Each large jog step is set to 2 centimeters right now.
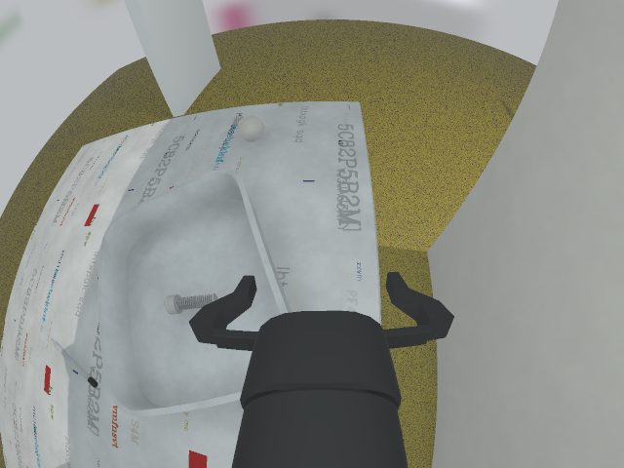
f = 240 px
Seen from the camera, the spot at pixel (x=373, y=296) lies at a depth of 21 centimeters.
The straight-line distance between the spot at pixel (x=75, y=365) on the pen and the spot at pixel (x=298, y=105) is 50 centimeters.
